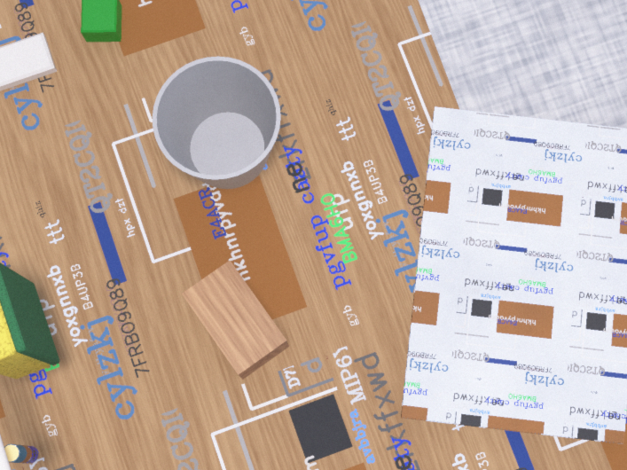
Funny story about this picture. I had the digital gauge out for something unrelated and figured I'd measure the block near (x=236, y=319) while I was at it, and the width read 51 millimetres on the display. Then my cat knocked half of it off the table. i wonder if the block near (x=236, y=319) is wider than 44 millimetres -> yes
